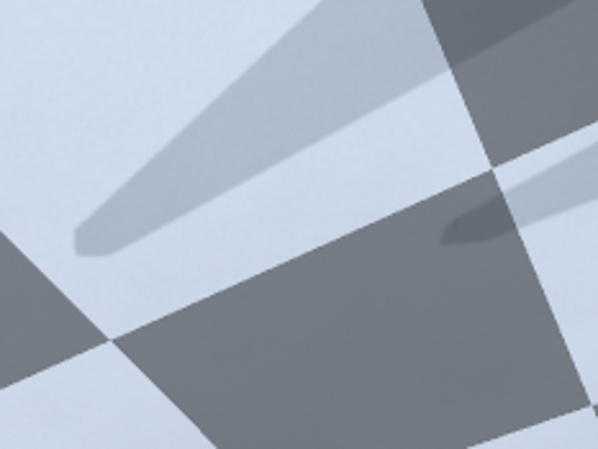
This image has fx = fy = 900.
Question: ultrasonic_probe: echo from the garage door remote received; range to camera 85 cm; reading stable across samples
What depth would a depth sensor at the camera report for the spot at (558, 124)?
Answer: The distance between the lens and the spot at (558, 124) is 11.5 cm.

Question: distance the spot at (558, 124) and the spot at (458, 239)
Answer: As the crow flies, the spot at (558, 124) to the spot at (458, 239) is 2 cm.

